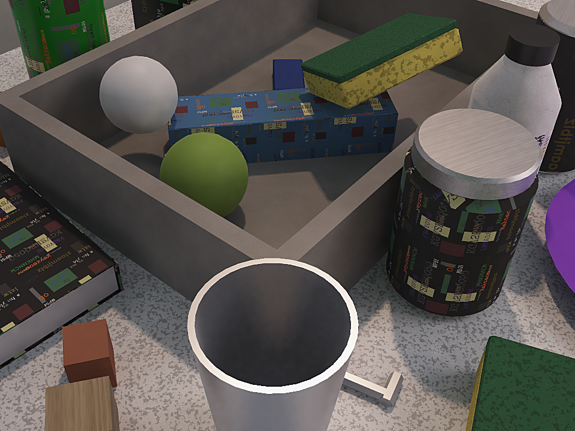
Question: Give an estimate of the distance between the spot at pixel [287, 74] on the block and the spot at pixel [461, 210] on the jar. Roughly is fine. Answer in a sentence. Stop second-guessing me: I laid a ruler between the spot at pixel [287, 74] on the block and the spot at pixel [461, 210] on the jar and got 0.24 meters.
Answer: I get 0.24 meters.

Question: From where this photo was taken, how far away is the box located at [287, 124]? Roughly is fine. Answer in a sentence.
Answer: The depth is 0.42 meters.

